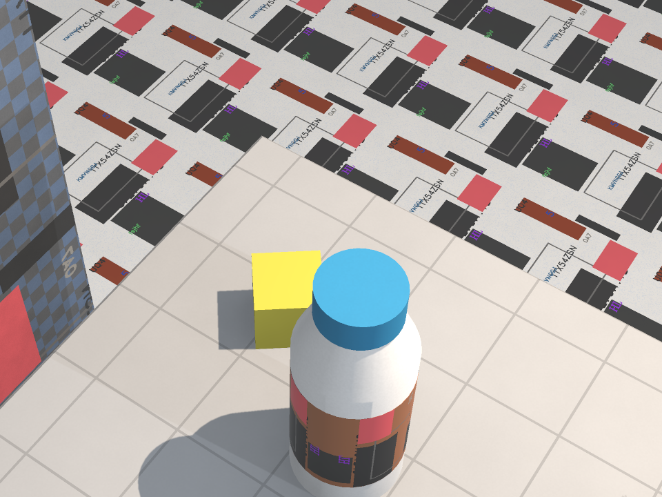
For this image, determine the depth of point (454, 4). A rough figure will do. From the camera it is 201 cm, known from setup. 201 cm.
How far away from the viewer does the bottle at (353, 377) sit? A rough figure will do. 37 cm.
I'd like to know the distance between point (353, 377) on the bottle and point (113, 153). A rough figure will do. 146 cm.
